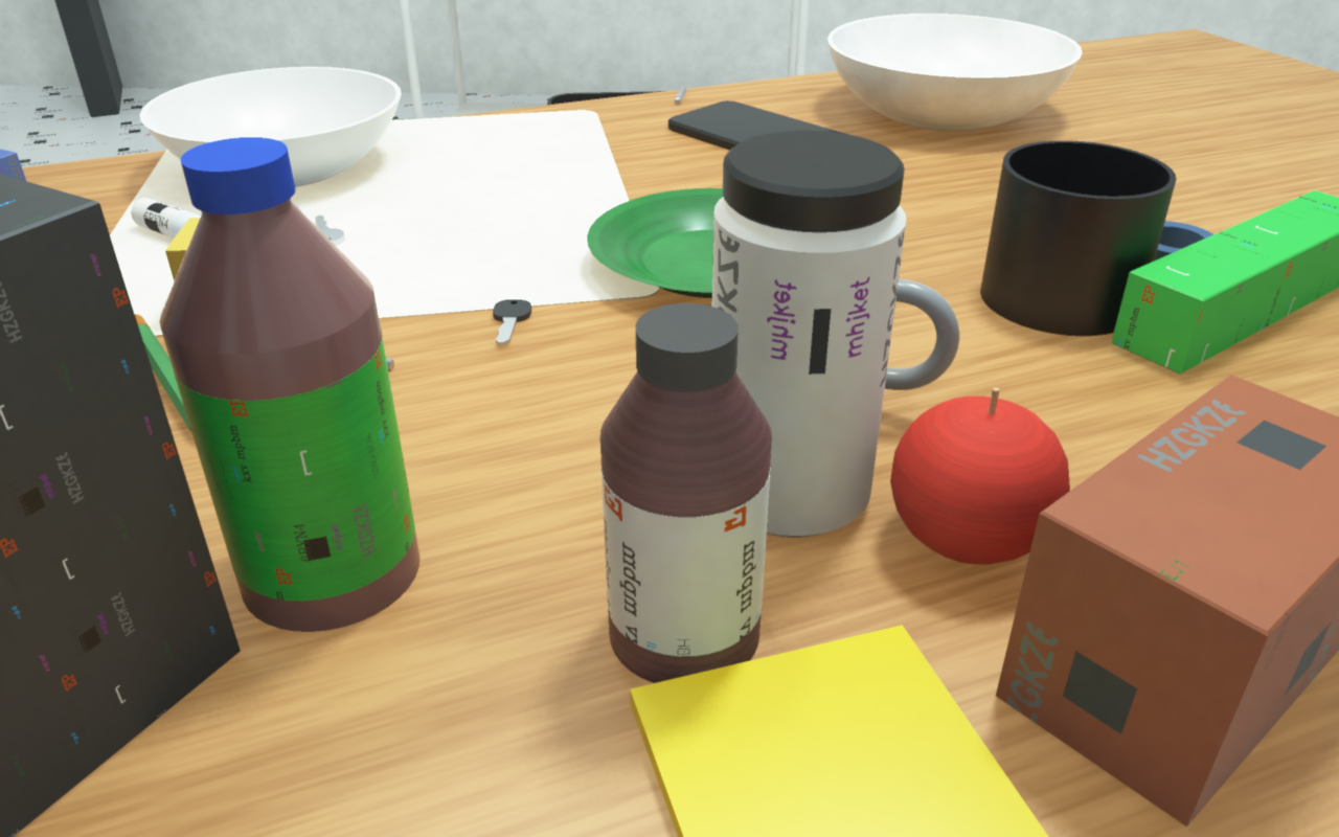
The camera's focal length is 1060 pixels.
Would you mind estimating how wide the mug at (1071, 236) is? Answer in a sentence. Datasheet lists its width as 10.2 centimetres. The mug at (1071, 236) measures 10.2 centimetres across.
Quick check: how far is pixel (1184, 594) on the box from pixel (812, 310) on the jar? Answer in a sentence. The Euclidean distance from pixel (1184, 594) on the box to pixel (812, 310) on the jar measures 17.8 centimetres.
